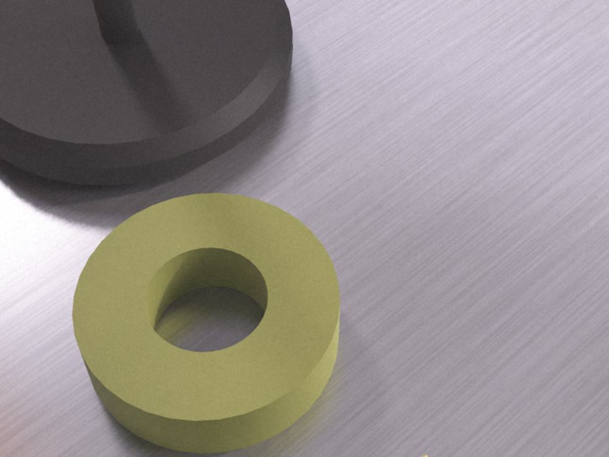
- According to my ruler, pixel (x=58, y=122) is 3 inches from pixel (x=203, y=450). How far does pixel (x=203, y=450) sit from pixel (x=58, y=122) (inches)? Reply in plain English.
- I'll go with the given 3 inches.
